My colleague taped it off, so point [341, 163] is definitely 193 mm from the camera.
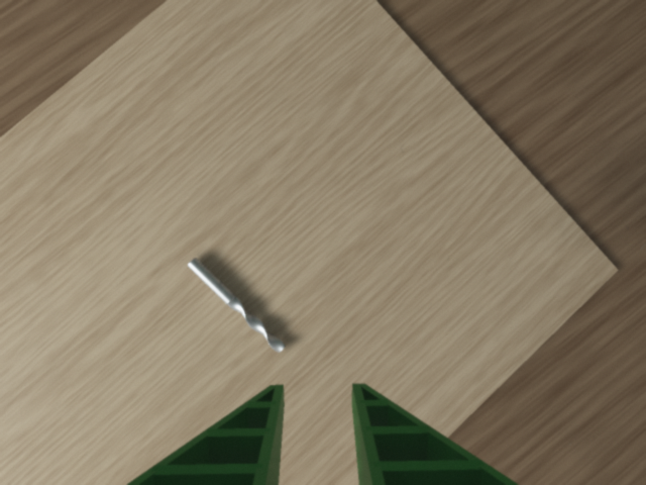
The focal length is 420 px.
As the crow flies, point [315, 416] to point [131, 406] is 80 mm.
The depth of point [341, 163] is 193 mm.
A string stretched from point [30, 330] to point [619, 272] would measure 268 mm.
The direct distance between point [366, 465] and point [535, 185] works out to 164 mm.
